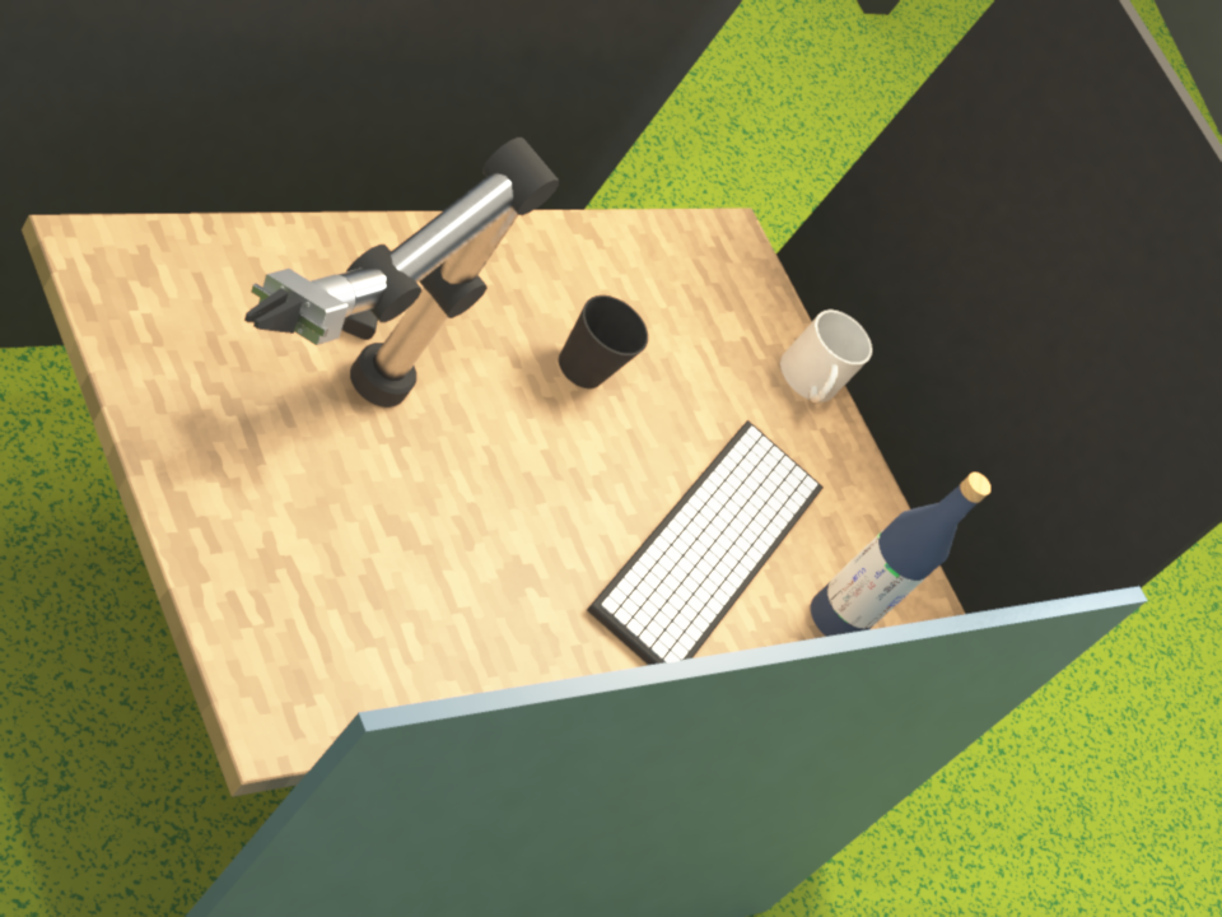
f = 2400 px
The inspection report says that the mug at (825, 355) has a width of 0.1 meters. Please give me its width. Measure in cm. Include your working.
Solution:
Physical size ≈ 10.0 cm (your figure)
Answer: 10.0 cm
